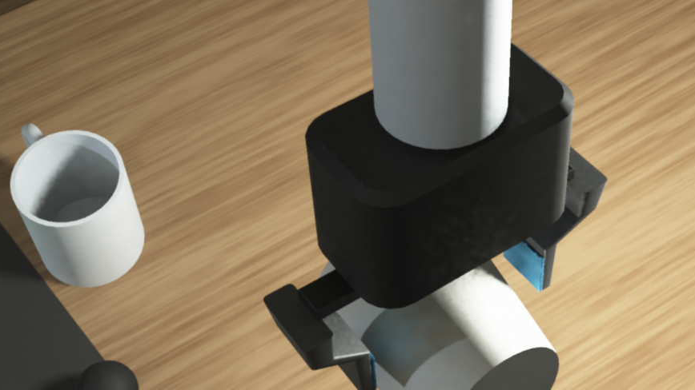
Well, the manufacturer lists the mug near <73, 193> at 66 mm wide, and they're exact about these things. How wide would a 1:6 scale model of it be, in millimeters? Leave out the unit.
11
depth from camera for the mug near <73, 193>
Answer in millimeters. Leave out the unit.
812
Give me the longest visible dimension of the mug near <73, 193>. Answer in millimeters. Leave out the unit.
105
